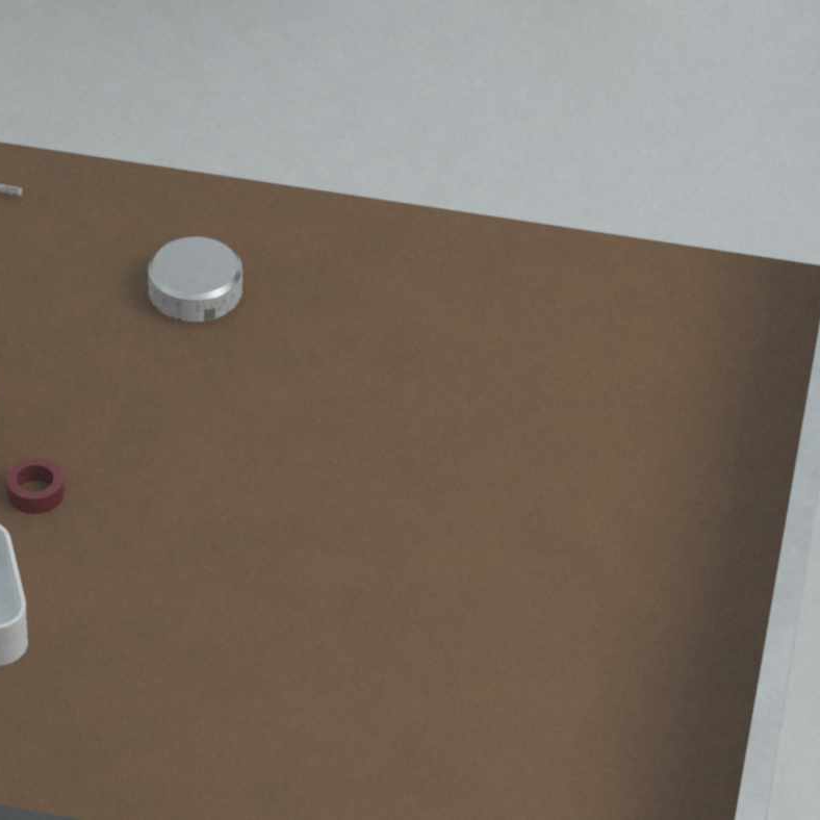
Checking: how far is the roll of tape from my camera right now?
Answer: approximately 3.17 meters
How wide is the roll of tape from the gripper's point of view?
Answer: approximately 0.05 meters
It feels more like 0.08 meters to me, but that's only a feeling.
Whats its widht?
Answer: approximately 0.05 meters
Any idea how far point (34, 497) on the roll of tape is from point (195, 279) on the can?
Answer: approximately 0.29 meters
